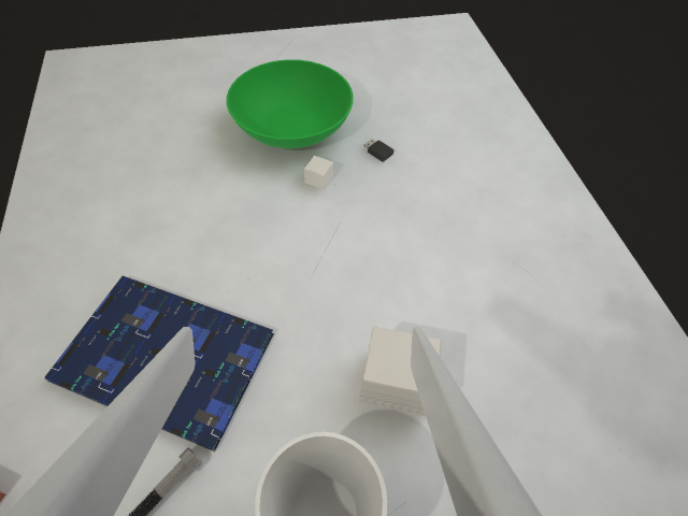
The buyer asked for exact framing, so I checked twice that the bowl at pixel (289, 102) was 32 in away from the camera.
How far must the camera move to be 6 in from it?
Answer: 26 in.
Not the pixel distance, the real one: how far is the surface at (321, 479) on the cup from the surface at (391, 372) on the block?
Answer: Around 5.1 in.
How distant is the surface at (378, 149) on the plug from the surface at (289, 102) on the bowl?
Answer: Around 7.5 in.
